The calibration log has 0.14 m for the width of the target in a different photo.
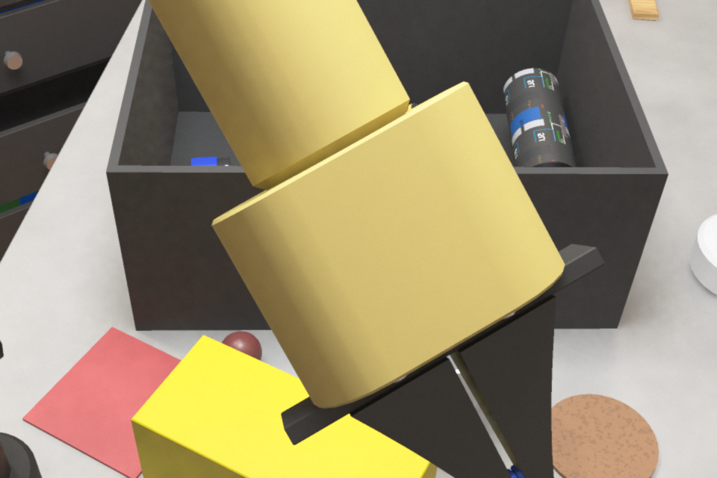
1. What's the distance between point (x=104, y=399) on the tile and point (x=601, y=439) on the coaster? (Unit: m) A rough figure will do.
roughly 0.38 m
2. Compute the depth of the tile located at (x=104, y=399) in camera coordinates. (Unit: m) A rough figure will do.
roughly 0.75 m
